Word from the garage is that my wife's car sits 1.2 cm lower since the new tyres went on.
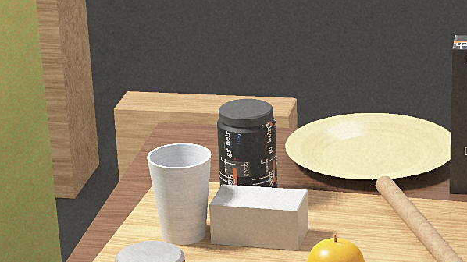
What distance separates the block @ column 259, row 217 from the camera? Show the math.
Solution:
True span ≈ 12.5 cm
Edge pixels: (209, 214), (307, 220)
Apparent span = √((307 - 209)² + (220 - 214)²) = 98 px
Focal length ≈ 1510 px
Distance from the camera = focal length · true span / apparent span = 1510 · 12.5 / 98 = 192.6 cm
